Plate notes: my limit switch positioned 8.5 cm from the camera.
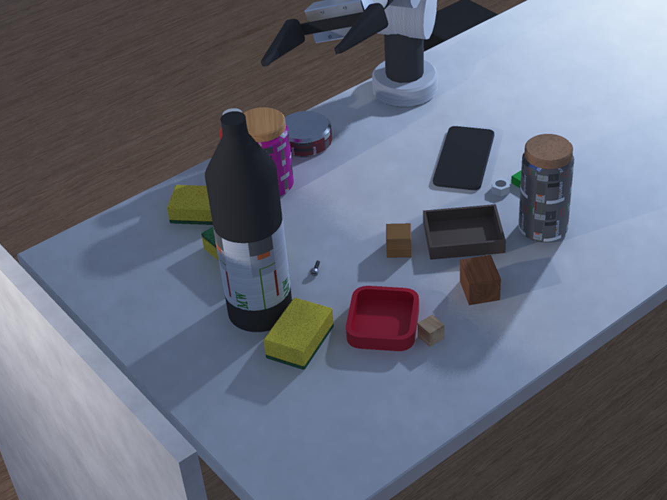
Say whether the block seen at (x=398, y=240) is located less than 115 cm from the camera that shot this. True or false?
False.
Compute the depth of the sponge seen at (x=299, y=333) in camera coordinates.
Around 149 cm.
